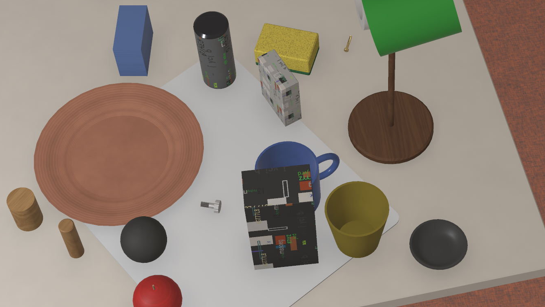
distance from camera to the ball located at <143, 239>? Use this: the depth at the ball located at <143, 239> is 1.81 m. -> 1.81 m
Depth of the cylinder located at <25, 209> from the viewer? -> 1.86 m
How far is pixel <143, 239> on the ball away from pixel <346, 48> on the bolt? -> 0.48 m
